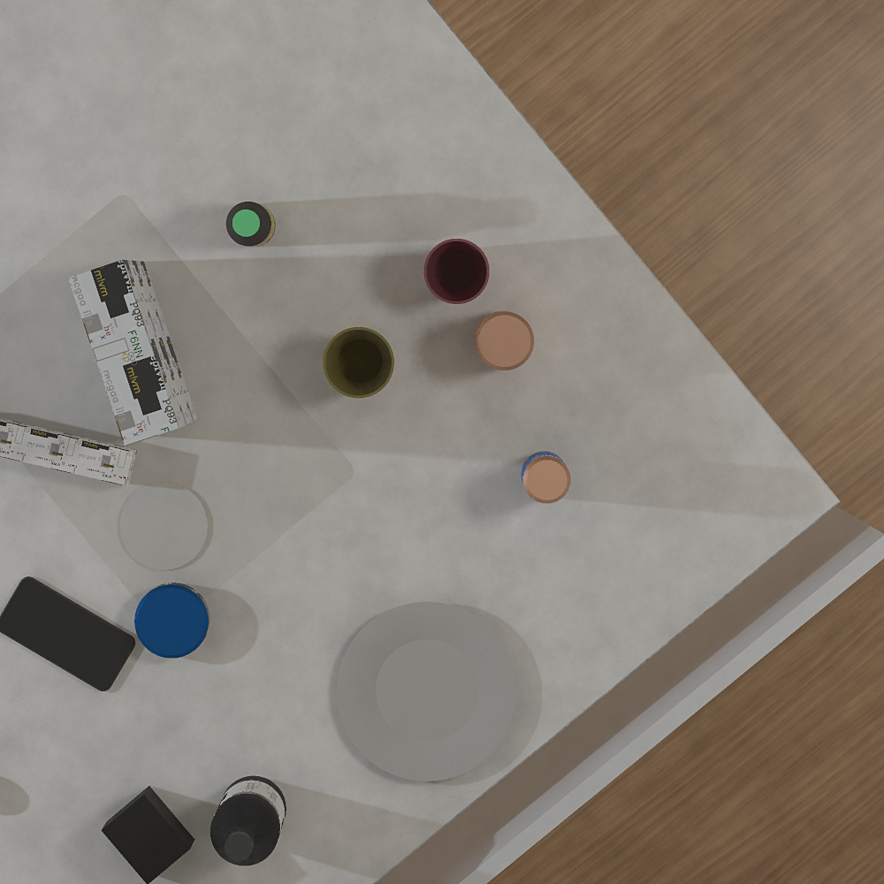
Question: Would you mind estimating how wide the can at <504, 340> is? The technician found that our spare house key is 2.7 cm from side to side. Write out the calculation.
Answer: Depth ≈ 415.5 cm
Edges: (475, 340), (533, 340)
Apparent span = 533 − 475 = 58 px
Focal length ≈ 3720 px
Physical span = depth × apparent span ÷ focal length = 415.5 × 58 ÷ 3720 = 6.5 cm
